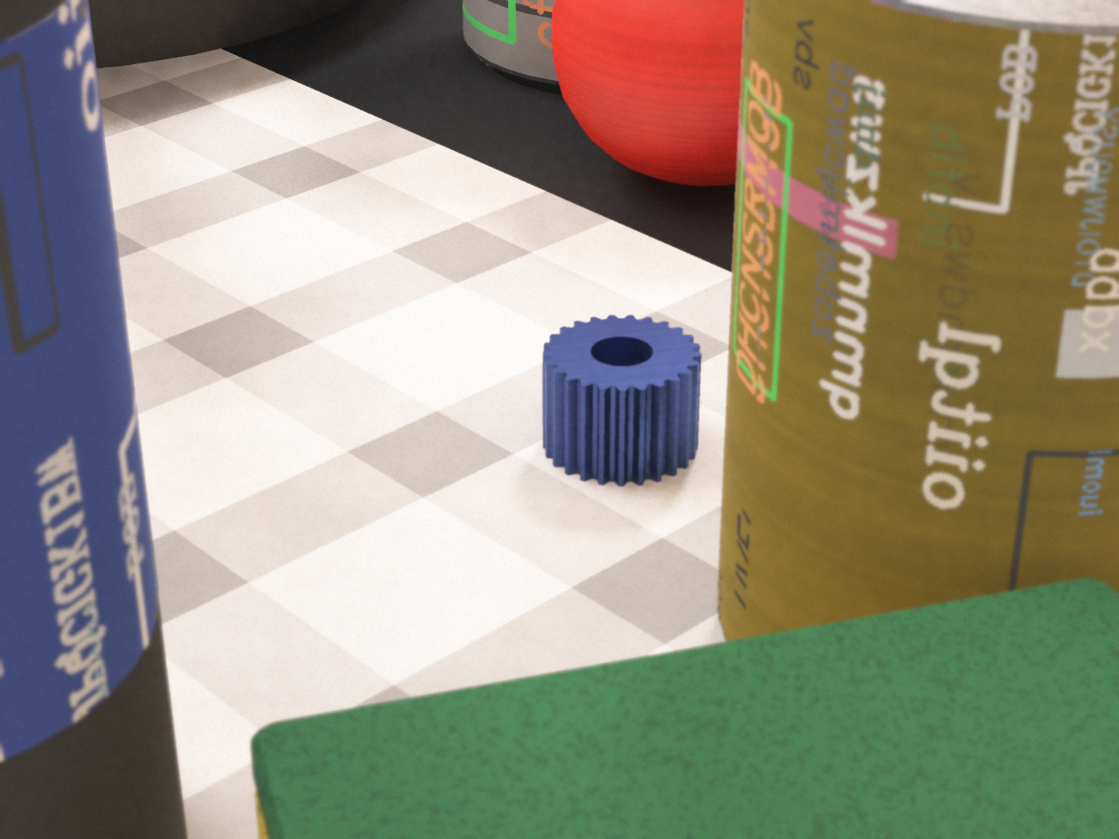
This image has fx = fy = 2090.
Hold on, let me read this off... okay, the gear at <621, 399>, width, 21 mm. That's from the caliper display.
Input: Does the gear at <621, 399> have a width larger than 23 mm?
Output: no
